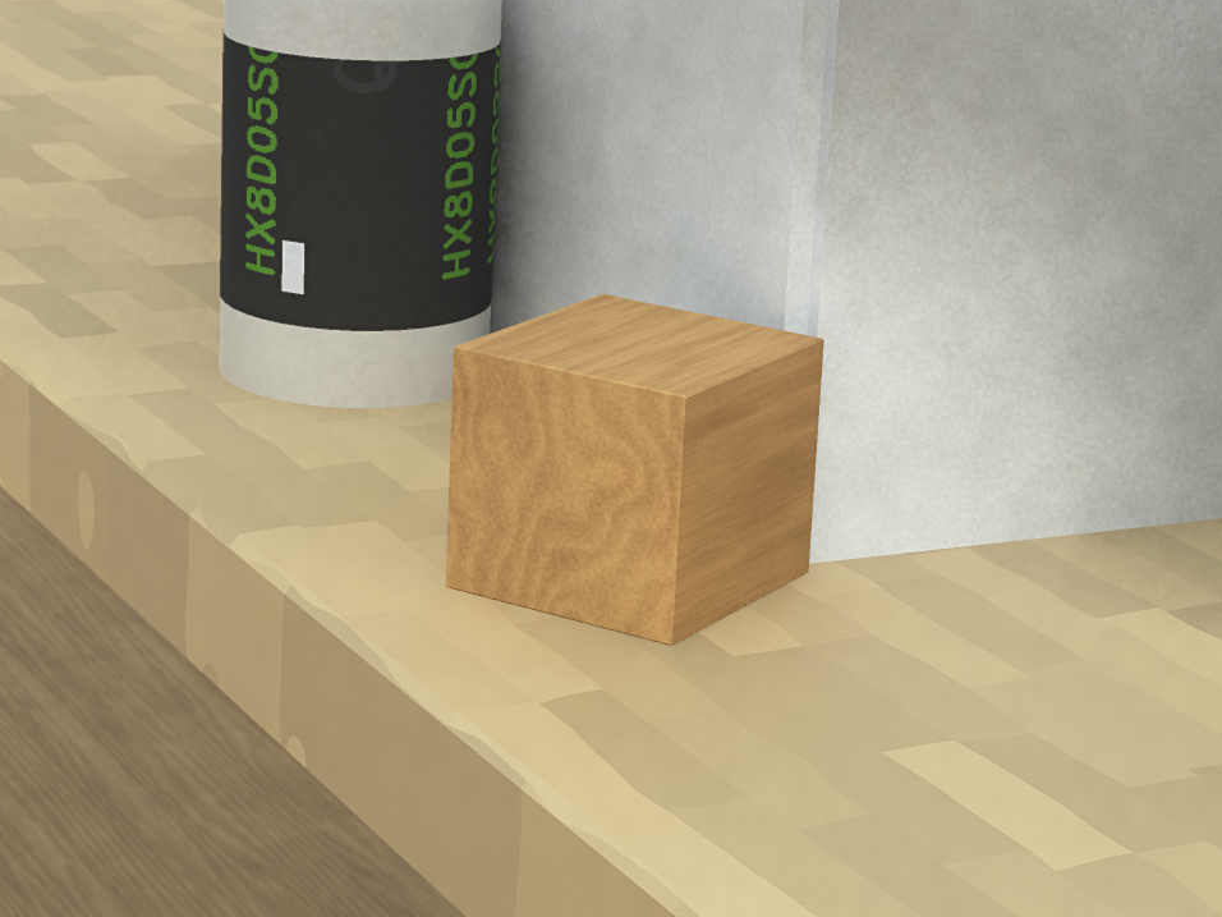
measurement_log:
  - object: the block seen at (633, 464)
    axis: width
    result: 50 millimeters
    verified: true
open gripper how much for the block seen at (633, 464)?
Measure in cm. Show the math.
Real size = 5.0 cm, as given
So the width is 5.0 cm.
